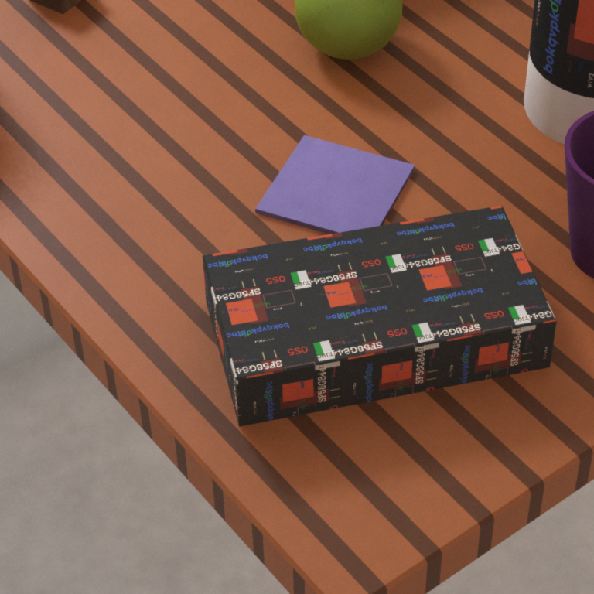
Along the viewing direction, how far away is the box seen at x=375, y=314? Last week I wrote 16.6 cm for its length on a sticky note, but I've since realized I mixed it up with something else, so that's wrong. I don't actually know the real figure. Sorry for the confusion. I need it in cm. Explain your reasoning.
Actual size ≈ 17.0 cm
Edges: (217, 341), (537, 280)
Size in the image = √((537 - 217)² + (341 - 280)²) = 326 px
Focal length ≈ 1570 px
Distance = focal length · actual size / size in the image = 1570 · 17.0 / 326 = 81.9 cm
